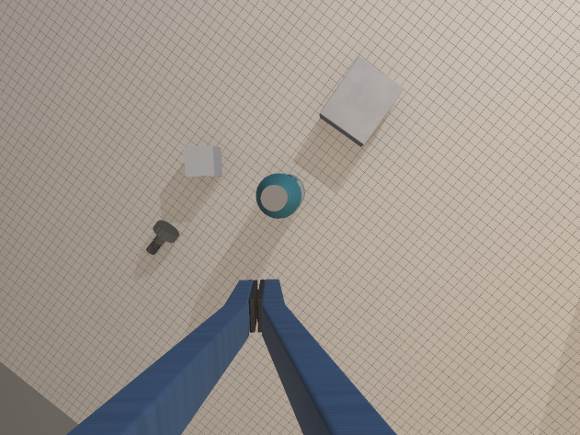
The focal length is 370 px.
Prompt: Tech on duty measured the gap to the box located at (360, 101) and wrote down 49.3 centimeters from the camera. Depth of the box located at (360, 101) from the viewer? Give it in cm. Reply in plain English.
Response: 49.3cm, as you mentioned.

